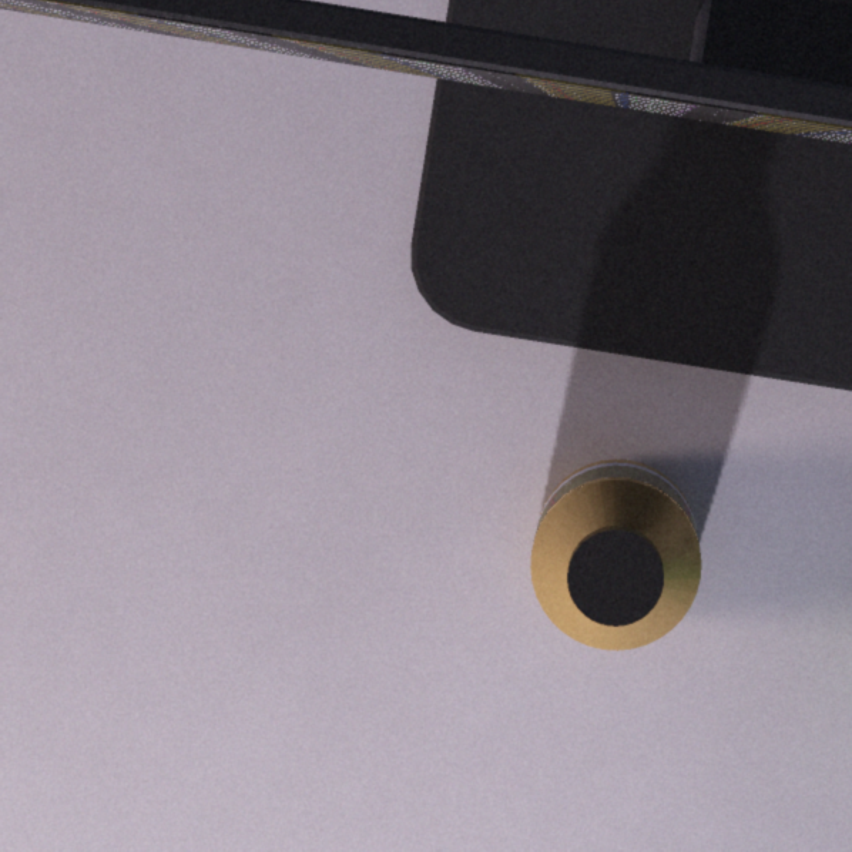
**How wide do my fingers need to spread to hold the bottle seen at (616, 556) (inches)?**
2.1 inches

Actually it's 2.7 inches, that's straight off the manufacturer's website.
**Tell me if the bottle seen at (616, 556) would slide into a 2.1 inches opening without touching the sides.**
no

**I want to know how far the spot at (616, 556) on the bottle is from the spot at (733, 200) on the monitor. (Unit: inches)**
7.9 inches

